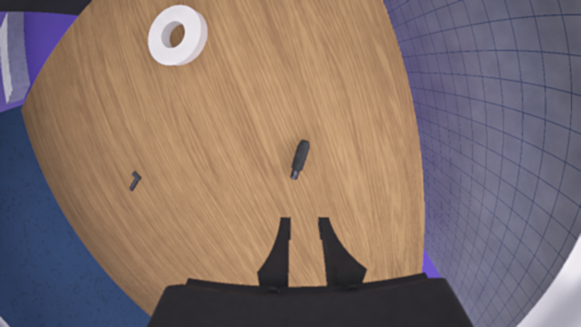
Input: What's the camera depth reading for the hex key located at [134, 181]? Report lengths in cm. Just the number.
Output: 26.9
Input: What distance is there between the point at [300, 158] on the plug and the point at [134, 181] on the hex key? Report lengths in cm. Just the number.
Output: 24.5
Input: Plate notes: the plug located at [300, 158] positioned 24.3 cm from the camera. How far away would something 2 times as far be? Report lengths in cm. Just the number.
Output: 48.6
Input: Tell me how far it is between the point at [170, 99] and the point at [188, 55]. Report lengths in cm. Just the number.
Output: 6.4
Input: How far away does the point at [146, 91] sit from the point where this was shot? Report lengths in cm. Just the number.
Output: 22.8
